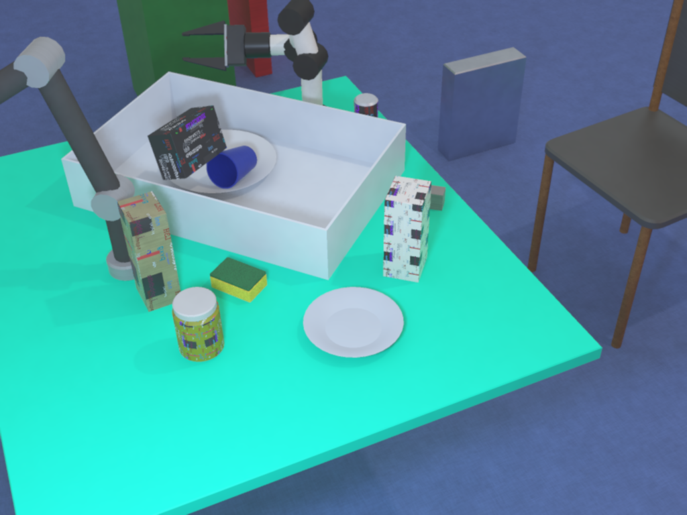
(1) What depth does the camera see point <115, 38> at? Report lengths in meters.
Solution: 4m.
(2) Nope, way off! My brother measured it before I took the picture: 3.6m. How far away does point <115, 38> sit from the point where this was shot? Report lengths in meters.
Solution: The answer is 3.6m.
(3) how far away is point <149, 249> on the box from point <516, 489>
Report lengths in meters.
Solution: Straight line: 1m.
